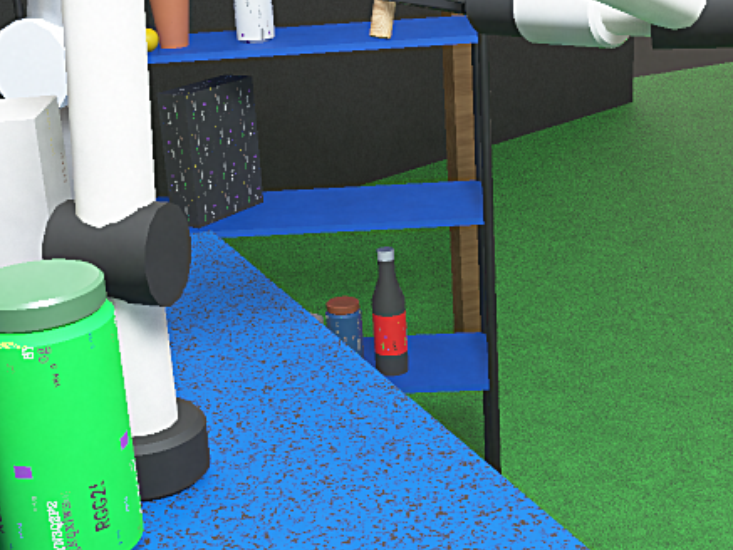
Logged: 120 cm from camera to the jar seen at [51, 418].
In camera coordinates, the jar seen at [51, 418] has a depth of 120 cm.
